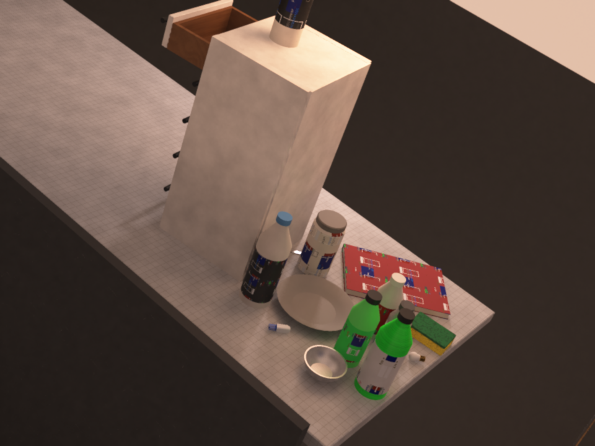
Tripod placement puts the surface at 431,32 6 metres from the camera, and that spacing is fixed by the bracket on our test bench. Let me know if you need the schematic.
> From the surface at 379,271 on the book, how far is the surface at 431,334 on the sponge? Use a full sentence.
The distance from the surface at 379,271 on the book to the surface at 431,334 on the sponge is 0.22 metres.
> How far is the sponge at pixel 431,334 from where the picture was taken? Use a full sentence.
The range from the camera to the sponge at pixel 431,334 is 1.94 metres.
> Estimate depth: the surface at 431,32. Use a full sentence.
The camera is separated from the surface at 431,32 by 6 metres.
